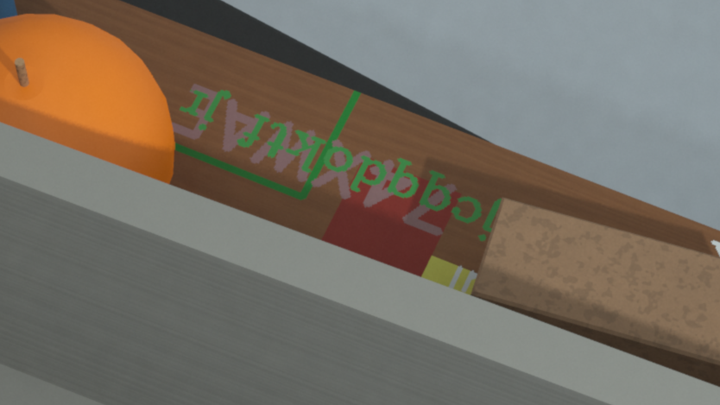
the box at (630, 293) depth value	57.2 cm
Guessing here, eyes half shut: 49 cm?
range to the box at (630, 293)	57.2 cm
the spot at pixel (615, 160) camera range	164.5 cm
